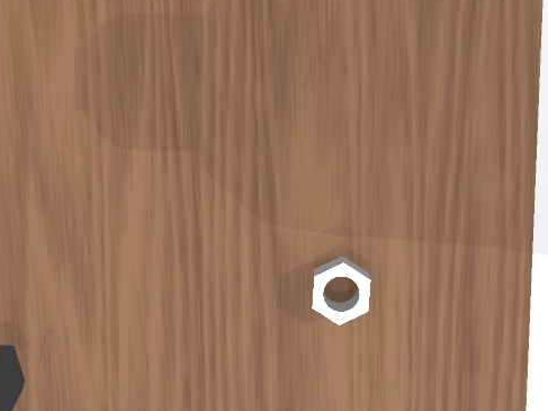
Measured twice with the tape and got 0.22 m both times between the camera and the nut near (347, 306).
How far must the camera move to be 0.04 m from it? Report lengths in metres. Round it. 0.18
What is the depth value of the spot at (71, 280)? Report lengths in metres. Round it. 0.23
